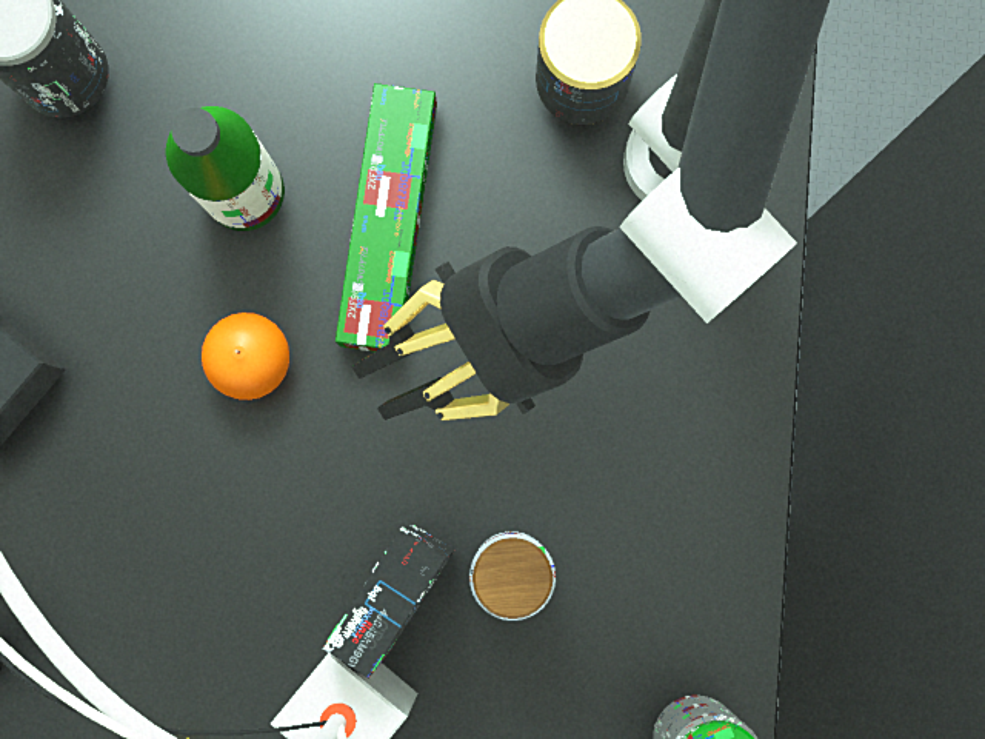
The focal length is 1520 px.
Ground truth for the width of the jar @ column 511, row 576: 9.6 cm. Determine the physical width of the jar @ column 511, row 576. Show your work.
Physical size ≈ 9.6 cm (as stated)
There's nothing to calculate: the width is 9.6 cm.
